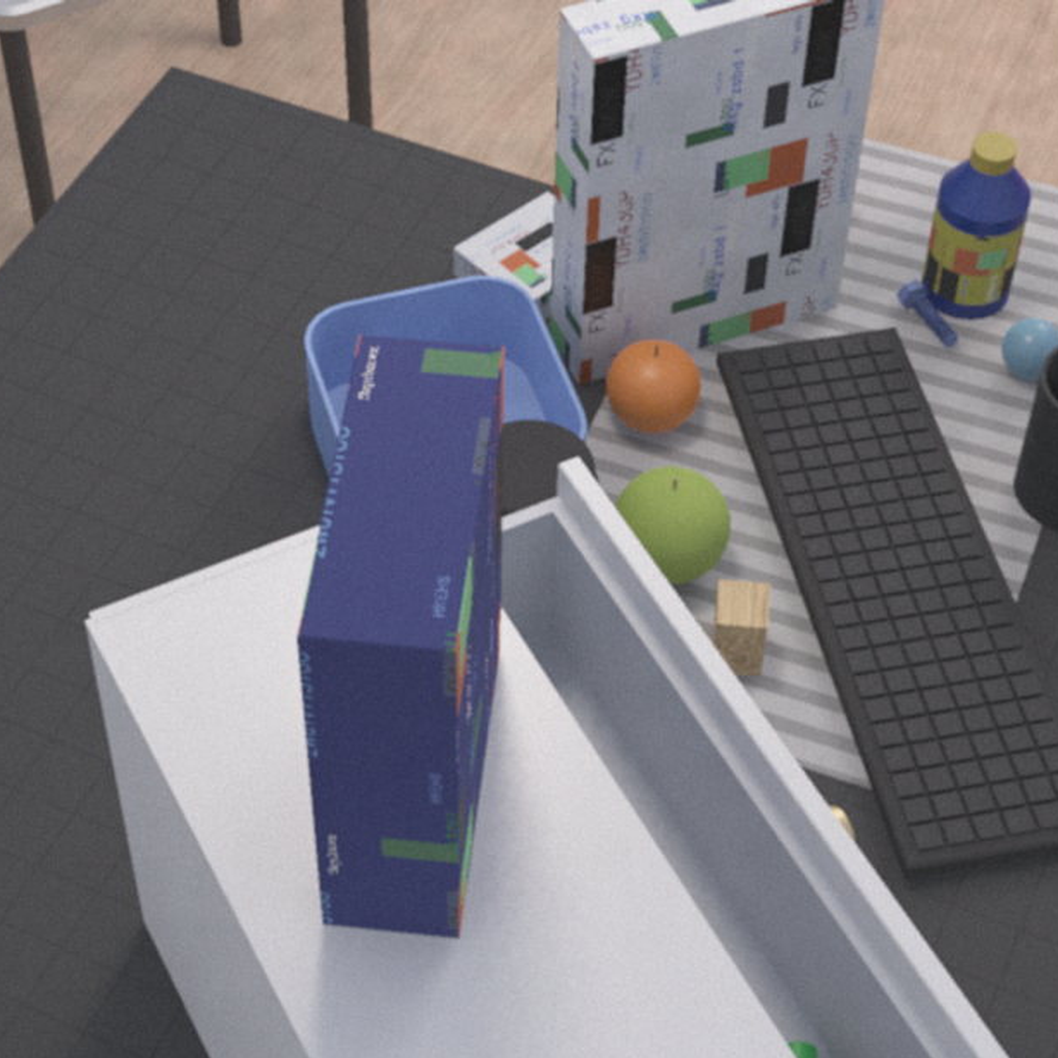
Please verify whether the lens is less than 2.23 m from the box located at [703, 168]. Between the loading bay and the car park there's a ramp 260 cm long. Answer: yes
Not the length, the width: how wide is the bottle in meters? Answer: 0.06
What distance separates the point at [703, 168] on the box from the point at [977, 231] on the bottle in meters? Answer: 0.22
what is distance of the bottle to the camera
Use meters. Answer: 1.7
